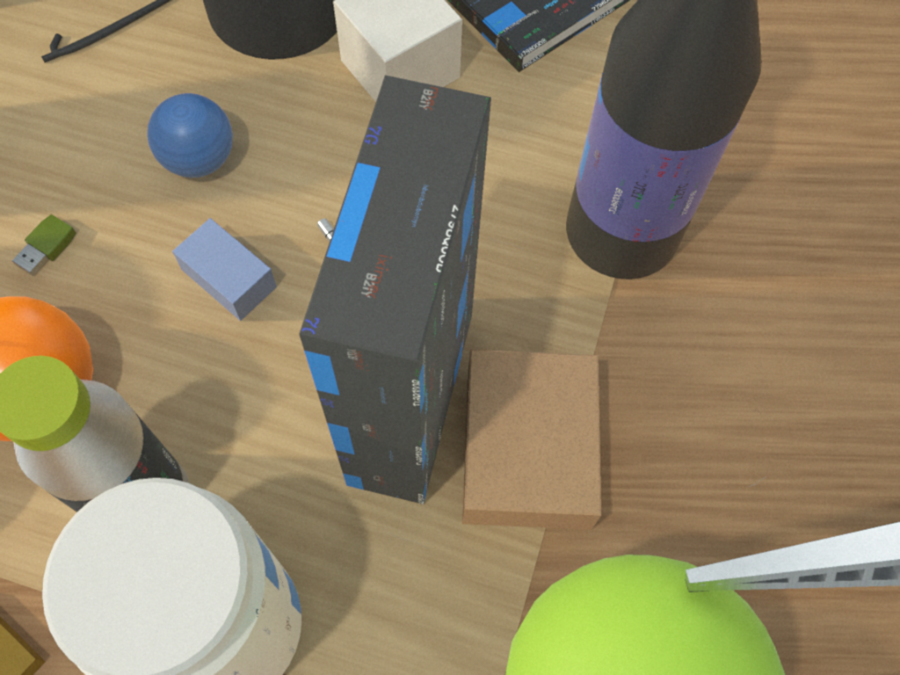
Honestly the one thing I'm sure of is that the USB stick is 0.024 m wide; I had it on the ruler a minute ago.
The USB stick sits 0.638 m from the camera.
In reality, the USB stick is 0.024 m wide.
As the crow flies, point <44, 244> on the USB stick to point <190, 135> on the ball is 0.121 m.
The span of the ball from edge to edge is 0.053 m.
